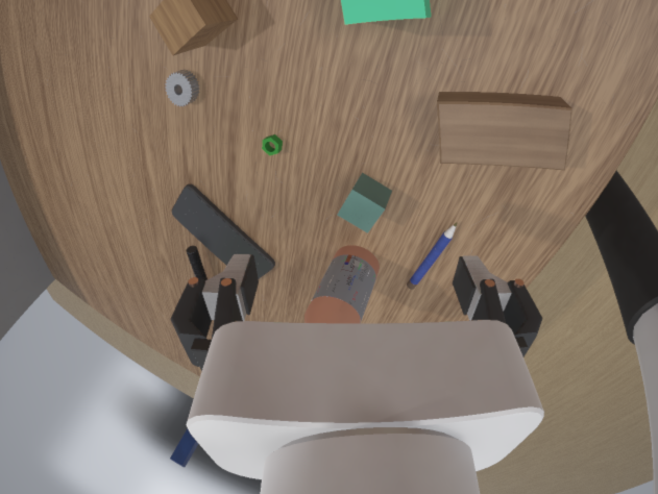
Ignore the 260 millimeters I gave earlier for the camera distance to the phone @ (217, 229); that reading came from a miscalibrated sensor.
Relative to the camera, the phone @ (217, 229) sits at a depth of 381 millimeters.
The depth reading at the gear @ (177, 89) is 276 millimeters.
